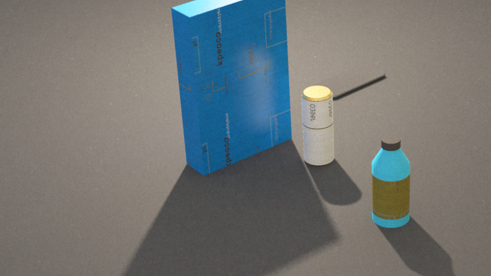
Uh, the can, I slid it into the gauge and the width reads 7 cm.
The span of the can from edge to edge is 7 cm.
